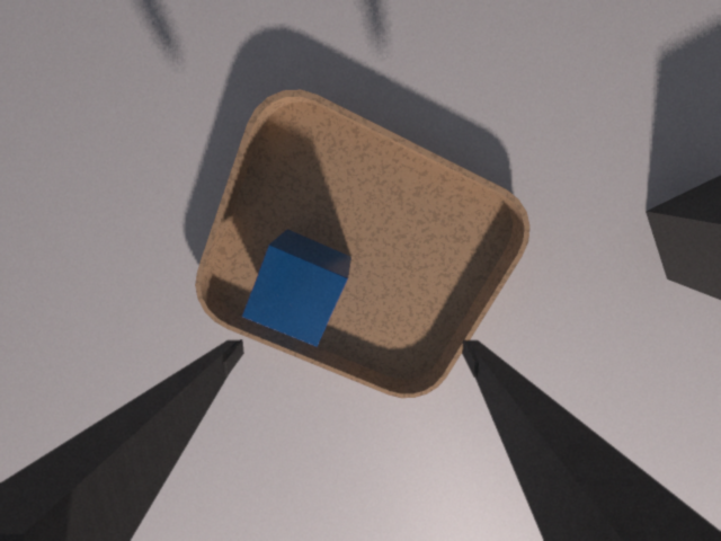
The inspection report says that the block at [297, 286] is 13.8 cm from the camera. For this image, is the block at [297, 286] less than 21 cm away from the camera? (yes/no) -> Yes.
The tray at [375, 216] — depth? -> 16.2 cm.
